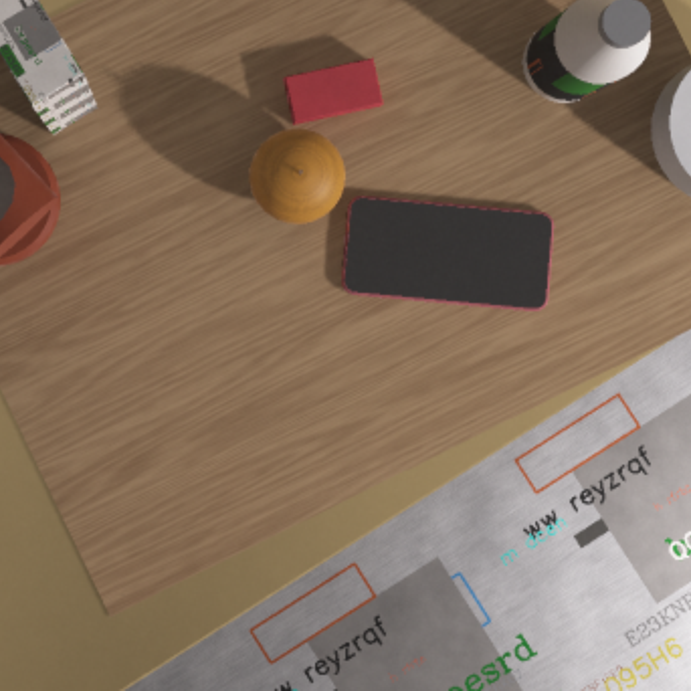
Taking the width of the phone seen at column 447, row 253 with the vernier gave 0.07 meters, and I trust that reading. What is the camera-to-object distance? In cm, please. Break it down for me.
Physical span ~ 7.0 cm (as stated)
Edge pixels: (443, 301), (452, 204)
Span in the image = sqrt((452 - 443)**2 + (301 - 204)**2) = 97 px
Focal length ~ 1760 px
Depth = focal length * physical span / span in the image = 1760 * 7.0 / 97 = 127.0 cm
